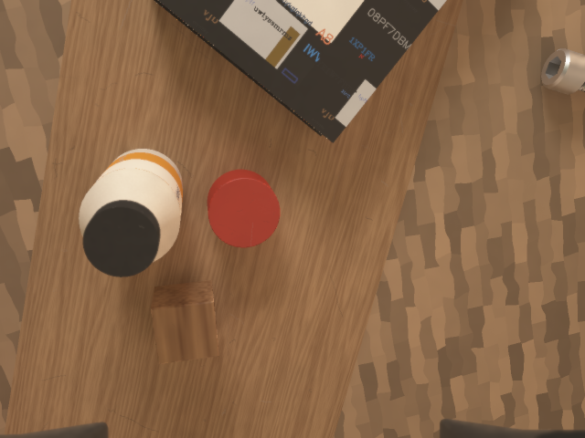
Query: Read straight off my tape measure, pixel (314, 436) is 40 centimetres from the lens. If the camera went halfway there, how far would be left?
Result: That would be 20 centimetres.
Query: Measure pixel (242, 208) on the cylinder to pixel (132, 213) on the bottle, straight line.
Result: 9.9 centimetres
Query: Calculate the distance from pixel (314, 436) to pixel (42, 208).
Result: I get 23.6 centimetres.
